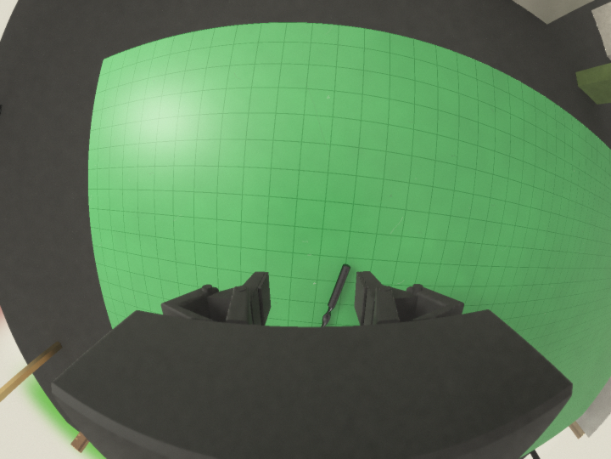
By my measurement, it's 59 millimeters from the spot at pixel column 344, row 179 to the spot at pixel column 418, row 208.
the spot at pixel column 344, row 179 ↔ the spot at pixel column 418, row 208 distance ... 59 millimeters.
